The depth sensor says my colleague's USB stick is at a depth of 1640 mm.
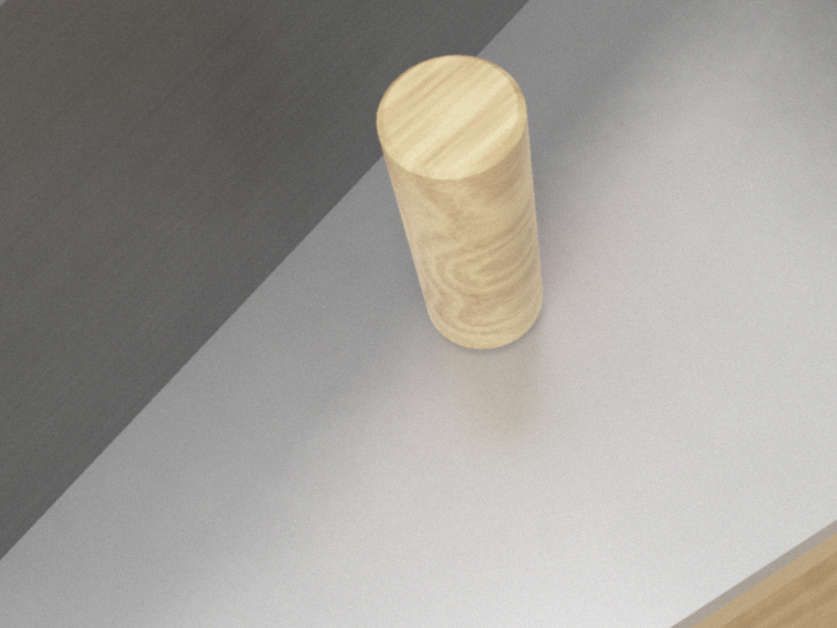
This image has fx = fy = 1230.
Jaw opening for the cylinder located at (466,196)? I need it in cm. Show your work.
Distance from the camera ≈ 24.1 cm
Opposite edges: (402, 218), (532, 186)
Span in the image = √((532 - 402)² + (218 - 186)²) = 134 px
True span = distance from the camera · span in the image / focal length = 24.1 · 134 / 1230 = 2.6 cm
